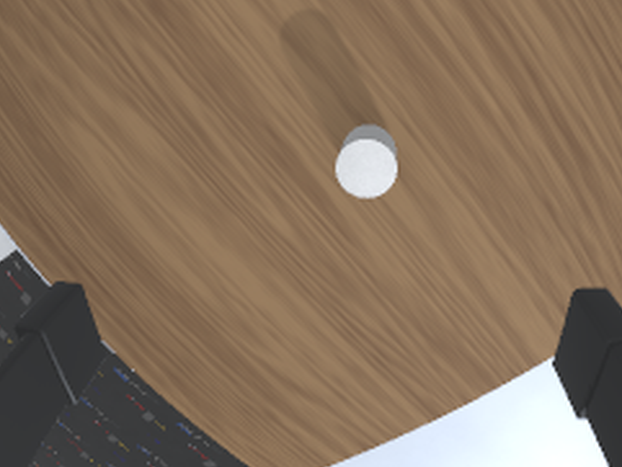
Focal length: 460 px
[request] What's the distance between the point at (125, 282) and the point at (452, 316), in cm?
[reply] Measured point to point, the point at (125, 282) and the point at (452, 316) are 16.4 cm apart.
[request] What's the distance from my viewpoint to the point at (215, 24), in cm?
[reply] The range from the camera to the point at (215, 24) is 16.4 cm.
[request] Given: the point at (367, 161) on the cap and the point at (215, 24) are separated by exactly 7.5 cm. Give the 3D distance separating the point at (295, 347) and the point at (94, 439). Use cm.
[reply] Going straight from the point at (295, 347) to the point at (94, 439) covers 170.8 cm.
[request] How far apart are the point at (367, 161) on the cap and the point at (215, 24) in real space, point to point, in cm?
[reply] The segment joining the point at (367, 161) on the cap and the point at (215, 24) has a length of 7.5 cm.
